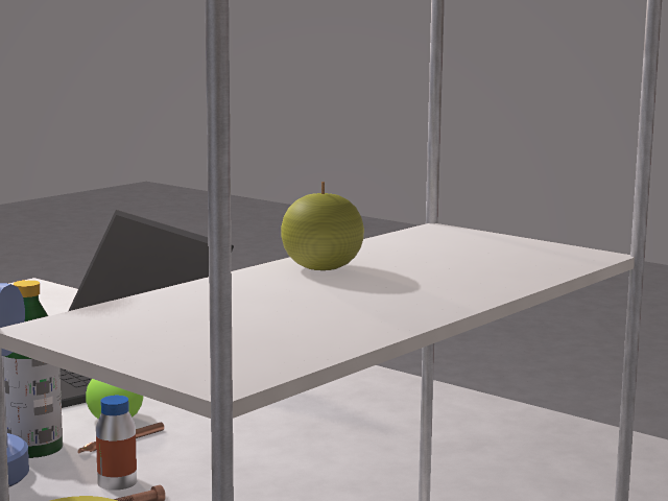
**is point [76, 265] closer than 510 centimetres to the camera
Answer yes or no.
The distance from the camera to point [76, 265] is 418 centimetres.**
yes

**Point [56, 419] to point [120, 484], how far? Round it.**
around 11 centimetres

